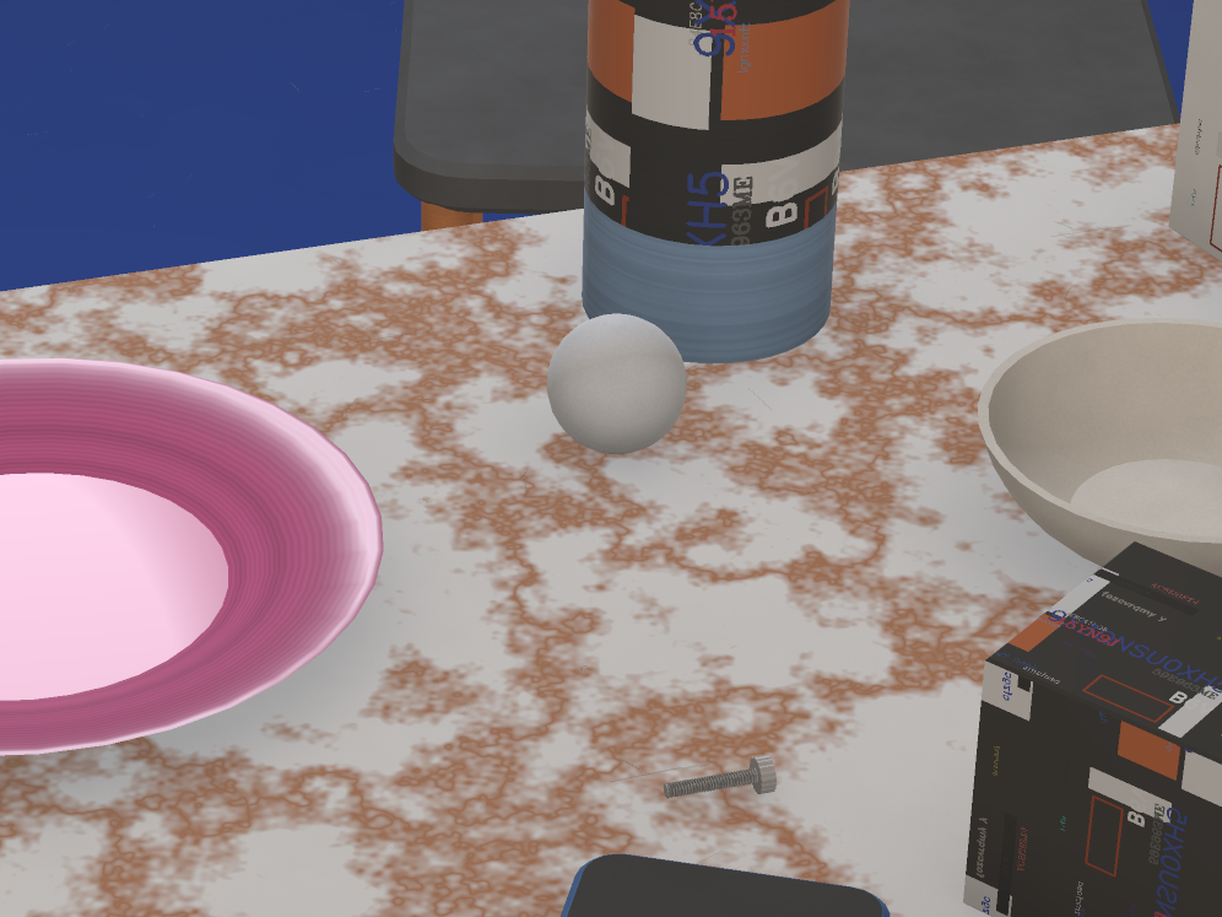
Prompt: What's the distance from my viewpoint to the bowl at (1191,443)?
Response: 116 centimetres

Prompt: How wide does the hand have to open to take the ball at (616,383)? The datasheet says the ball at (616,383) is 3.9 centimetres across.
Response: 3.9 centimetres

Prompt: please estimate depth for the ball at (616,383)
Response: 112.5 centimetres

